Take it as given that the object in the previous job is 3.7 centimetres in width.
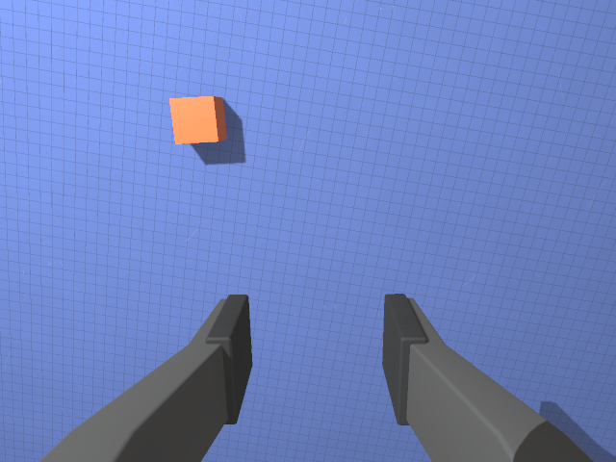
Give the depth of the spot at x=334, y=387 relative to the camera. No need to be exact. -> Roughly 35 centimetres.
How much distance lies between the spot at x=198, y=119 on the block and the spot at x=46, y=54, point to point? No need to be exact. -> Roughly 12 centimetres.
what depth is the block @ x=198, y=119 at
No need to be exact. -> Roughly 27 centimetres.
